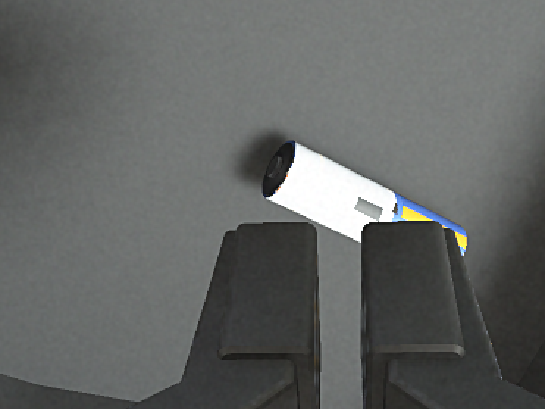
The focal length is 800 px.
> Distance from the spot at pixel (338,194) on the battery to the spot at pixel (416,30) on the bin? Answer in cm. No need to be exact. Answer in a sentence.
Measured in 3D, the distance from the spot at pixel (416,30) on the bin to the spot at pixel (338,194) on the battery is 4 cm.
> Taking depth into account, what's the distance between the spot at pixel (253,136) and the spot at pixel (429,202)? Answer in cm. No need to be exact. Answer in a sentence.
Measured in 3D, the distance from the spot at pixel (253,136) to the spot at pixel (429,202) is 5 cm.
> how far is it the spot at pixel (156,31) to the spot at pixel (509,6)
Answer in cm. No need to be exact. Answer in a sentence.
The vector from the spot at pixel (156,31) to the spot at pixel (509,6) has a length of 8 cm.
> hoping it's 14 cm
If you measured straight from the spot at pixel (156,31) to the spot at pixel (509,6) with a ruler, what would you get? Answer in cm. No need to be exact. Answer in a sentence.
The 3D distance between the spot at pixel (156,31) and the spot at pixel (509,6) comes to 8 cm.
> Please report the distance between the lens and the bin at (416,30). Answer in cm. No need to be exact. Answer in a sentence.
The camera sees the bin at (416,30) at a depth of 18 cm.
